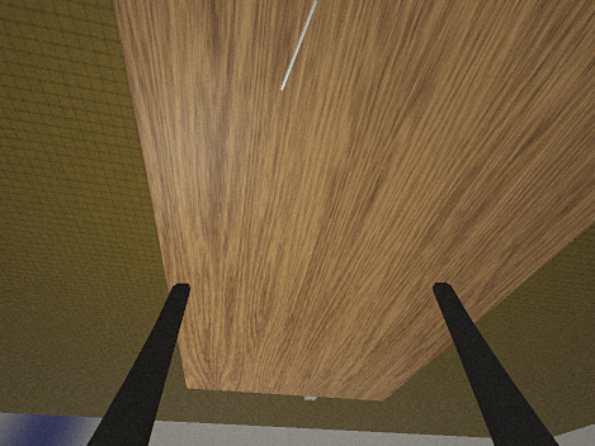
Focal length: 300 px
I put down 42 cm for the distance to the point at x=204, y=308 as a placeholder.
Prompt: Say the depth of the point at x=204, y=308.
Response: roughly 54.5 cm

